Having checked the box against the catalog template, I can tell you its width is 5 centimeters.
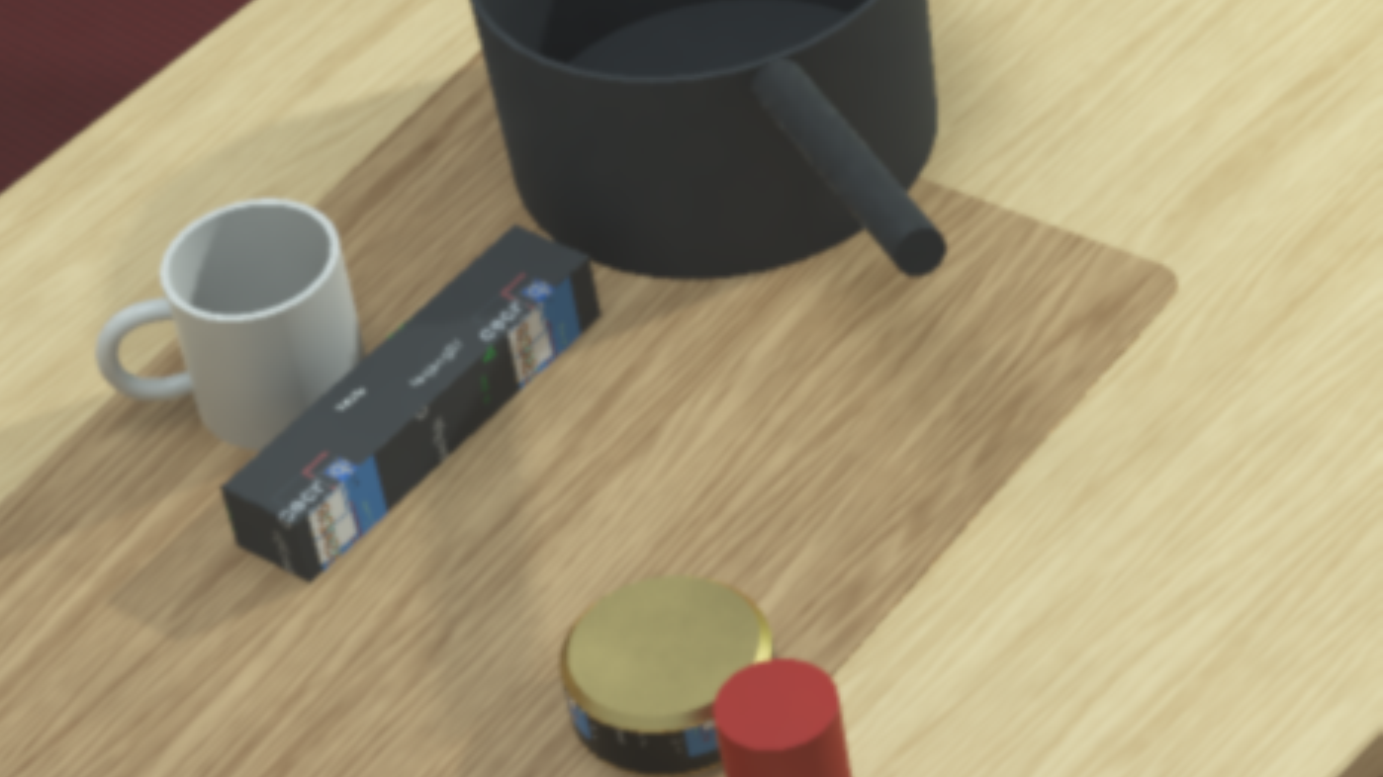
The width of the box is 5 centimeters.
